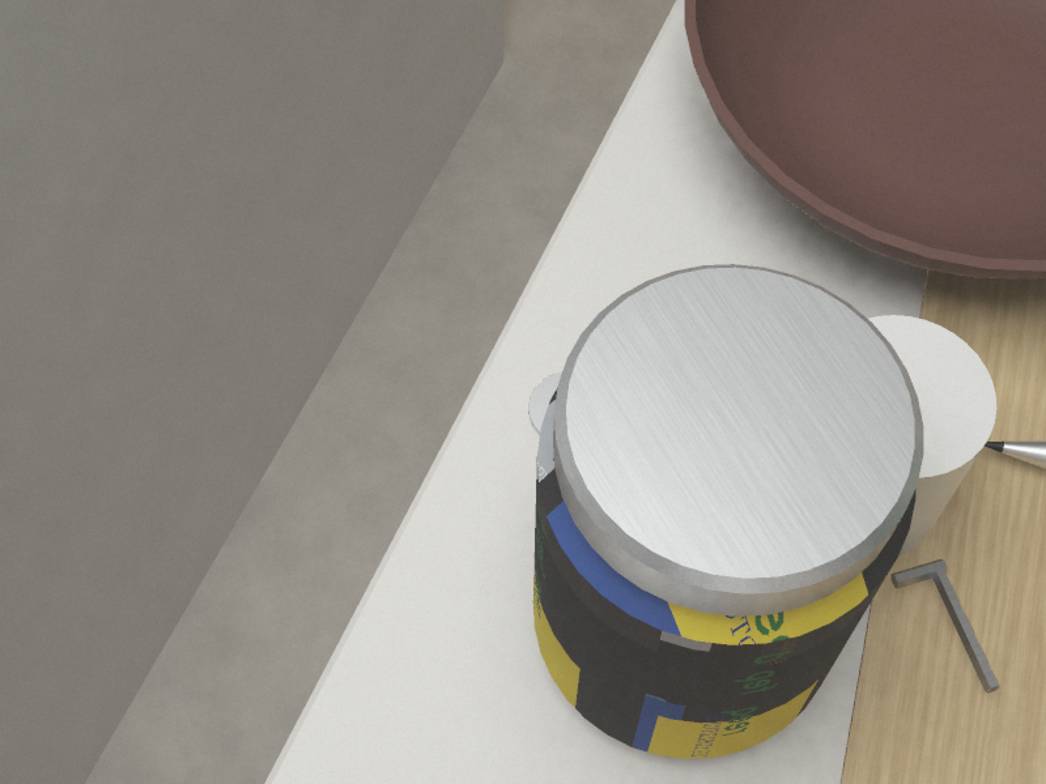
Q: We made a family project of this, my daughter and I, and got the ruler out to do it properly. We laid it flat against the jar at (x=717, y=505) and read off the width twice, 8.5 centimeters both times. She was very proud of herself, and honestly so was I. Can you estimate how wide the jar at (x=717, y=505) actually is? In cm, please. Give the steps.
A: Actual size = 8.5 cm (as stated)
So the width is 8.5 cm.
